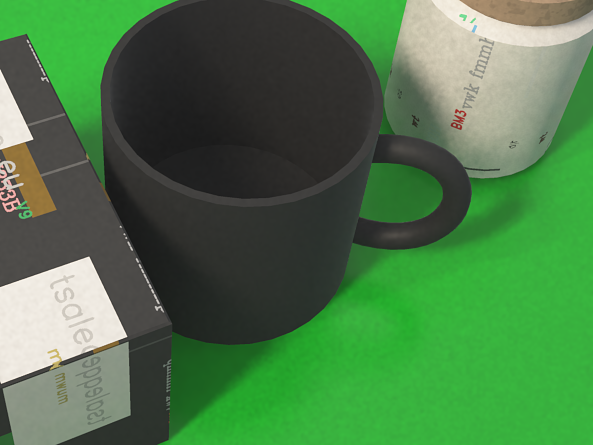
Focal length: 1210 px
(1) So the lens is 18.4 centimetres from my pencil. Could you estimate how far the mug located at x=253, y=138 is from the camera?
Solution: 47.7 centimetres
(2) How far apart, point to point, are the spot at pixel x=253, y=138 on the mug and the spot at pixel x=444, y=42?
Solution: 8.8 centimetres
